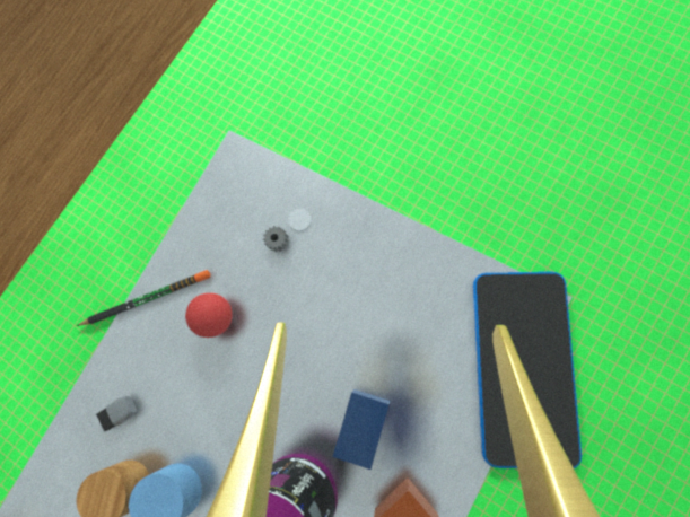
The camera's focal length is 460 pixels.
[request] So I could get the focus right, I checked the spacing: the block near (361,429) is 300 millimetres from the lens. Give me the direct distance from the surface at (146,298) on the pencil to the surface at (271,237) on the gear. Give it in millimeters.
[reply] Straight line: 106 millimetres.
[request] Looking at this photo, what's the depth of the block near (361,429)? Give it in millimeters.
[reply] That's 300 millimetres.
